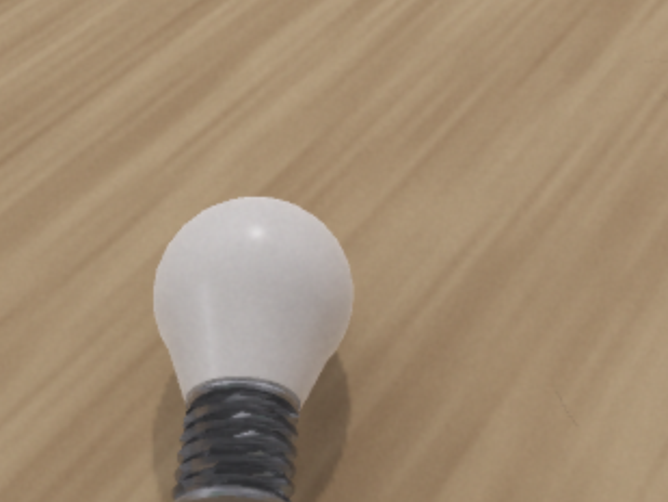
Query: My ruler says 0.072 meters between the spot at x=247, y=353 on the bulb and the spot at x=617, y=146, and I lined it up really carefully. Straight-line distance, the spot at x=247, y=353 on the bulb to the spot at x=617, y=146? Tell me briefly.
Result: 0.072 meters
